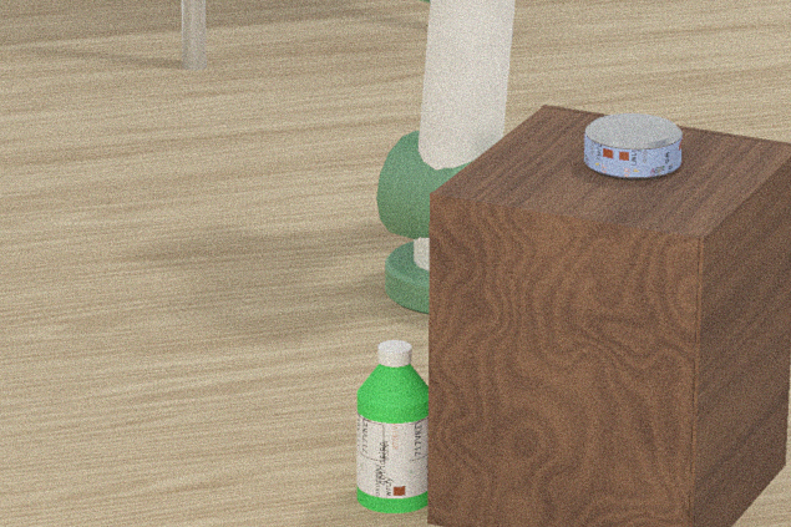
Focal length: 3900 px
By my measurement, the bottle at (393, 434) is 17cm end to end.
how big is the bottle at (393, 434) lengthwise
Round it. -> 17cm.
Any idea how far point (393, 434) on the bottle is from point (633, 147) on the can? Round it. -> 37cm.
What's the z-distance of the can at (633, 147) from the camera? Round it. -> 366cm.
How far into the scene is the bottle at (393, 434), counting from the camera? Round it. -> 376cm.
